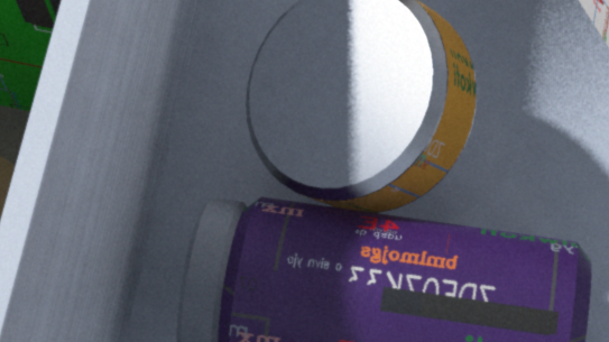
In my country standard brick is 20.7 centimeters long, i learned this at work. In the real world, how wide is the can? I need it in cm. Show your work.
Distance from the camera ≈ 59.7 cm
Edges: (262, 42), (459, 154)
Size in pixels = √((459 − 262)² + (154 − 42)²) = 227 px
Focal length ≈ 1590 px
Actual size = distance from the camera × size in pixels ÷ focal length = 59.7 × 227 ÷ 1590 = 8.5 cm
